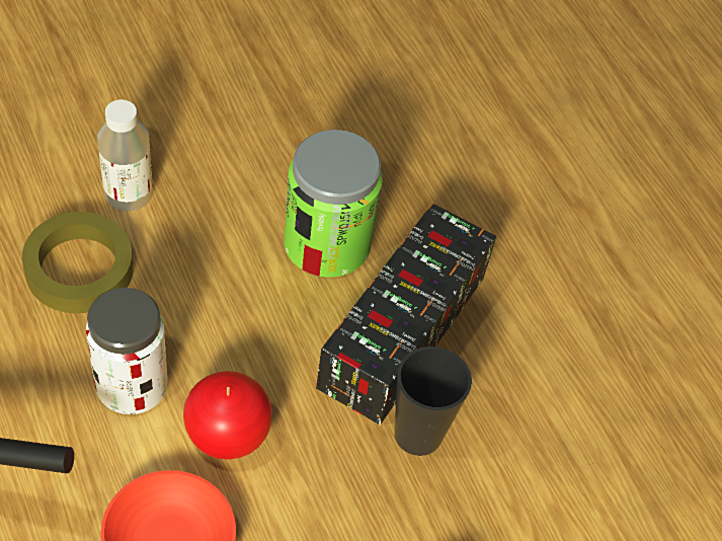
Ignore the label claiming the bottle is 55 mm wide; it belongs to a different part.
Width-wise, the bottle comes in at 49 mm.
